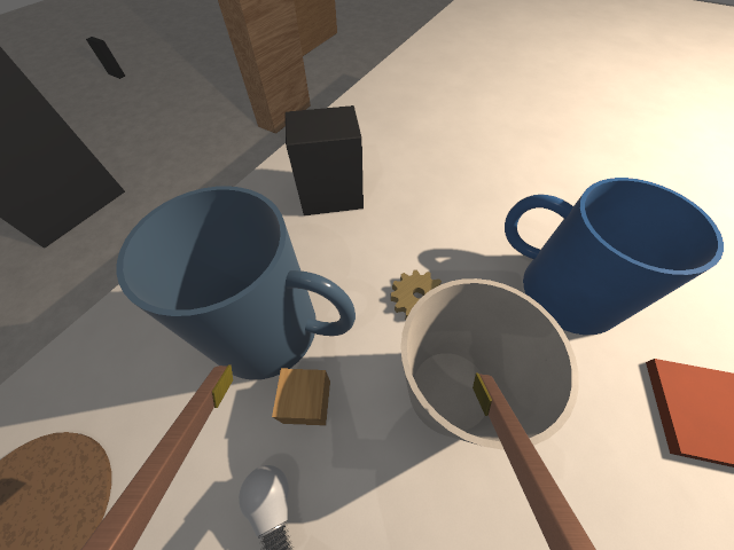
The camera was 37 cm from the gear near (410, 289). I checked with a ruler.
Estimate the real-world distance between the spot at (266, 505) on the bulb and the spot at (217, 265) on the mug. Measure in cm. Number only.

21.9

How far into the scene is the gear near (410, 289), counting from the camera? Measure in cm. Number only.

37

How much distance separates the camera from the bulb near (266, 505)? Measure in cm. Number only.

24.1

